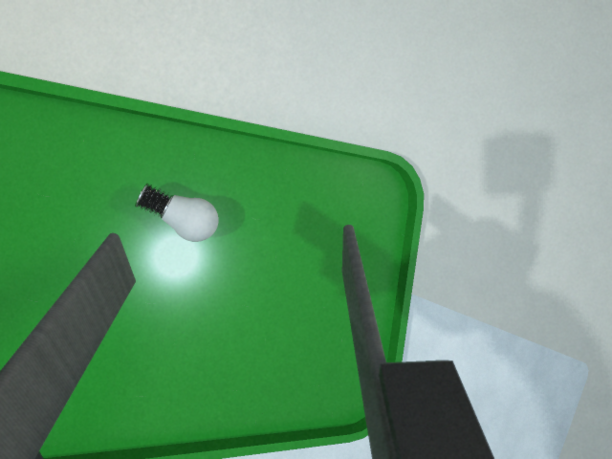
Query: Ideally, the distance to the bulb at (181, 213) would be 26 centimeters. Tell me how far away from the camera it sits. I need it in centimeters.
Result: 18.3
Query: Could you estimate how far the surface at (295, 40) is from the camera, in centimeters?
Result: 21.7
